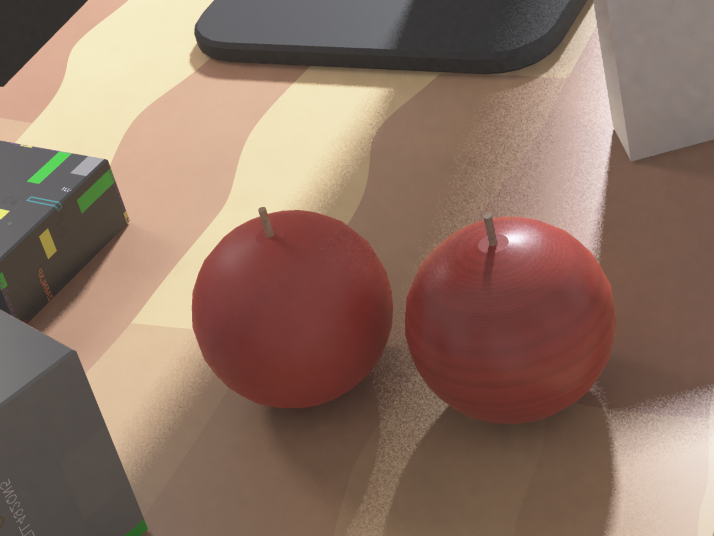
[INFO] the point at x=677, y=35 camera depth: 62.3 centimetres
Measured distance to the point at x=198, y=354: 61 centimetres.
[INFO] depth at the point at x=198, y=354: 61 centimetres
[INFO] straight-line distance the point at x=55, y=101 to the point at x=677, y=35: 28.6 centimetres
